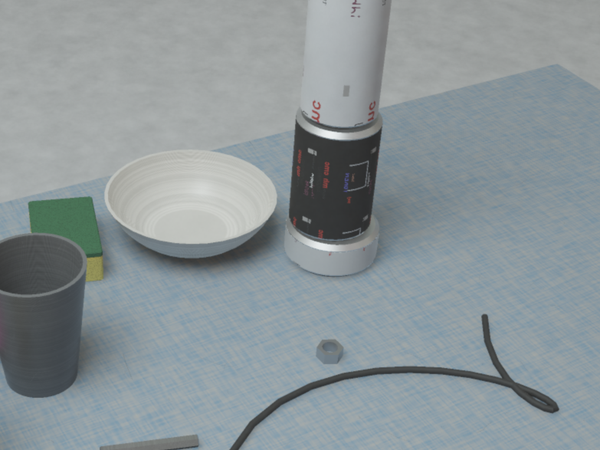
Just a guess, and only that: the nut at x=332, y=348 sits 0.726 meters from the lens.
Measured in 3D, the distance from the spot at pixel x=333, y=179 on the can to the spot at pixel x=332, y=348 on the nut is 0.143 meters.
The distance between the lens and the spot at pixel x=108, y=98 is 2.748 meters.
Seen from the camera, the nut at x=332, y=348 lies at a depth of 0.941 meters.
